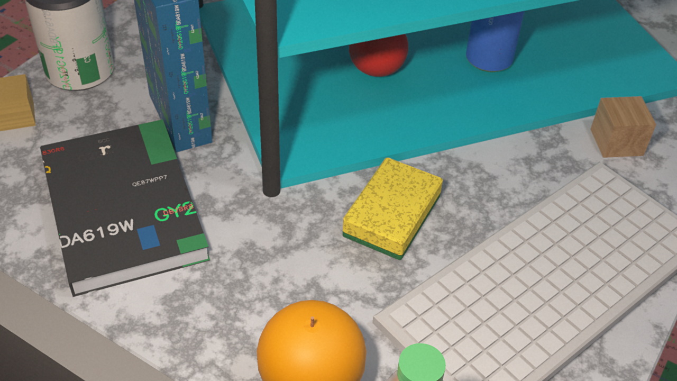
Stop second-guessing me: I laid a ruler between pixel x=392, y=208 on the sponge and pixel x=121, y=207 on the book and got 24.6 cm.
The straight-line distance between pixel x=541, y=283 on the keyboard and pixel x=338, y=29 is 27.9 cm.
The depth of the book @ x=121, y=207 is 78.2 cm.
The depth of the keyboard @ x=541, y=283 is 74.2 cm.
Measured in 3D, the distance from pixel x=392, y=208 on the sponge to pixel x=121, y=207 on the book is 24.6 cm.
